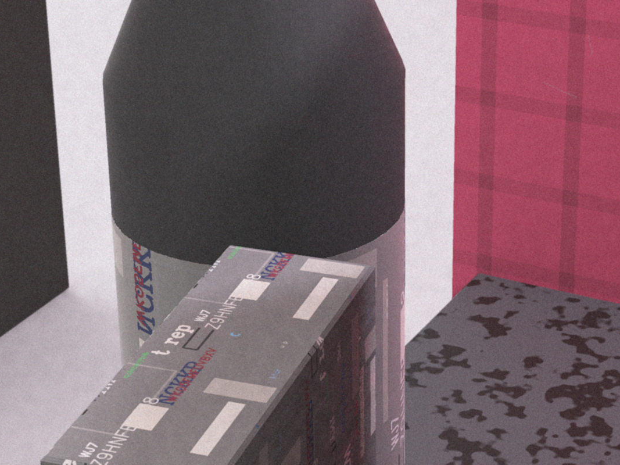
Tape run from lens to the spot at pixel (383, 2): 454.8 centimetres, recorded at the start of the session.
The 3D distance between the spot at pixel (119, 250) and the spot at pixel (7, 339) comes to 252.7 centimetres.
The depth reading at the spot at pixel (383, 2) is 454.8 centimetres.
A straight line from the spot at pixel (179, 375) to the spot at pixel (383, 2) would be 410.7 centimetres long.
